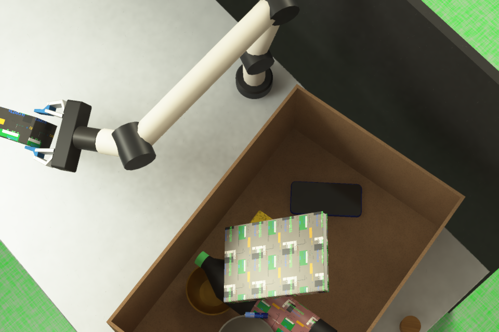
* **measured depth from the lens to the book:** 1.72 metres.
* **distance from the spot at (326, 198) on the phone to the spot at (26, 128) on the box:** 0.65 metres.
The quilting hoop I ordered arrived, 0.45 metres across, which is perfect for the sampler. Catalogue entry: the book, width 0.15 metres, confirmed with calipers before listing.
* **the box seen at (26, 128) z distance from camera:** 1.76 metres.
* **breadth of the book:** 0.15 metres.
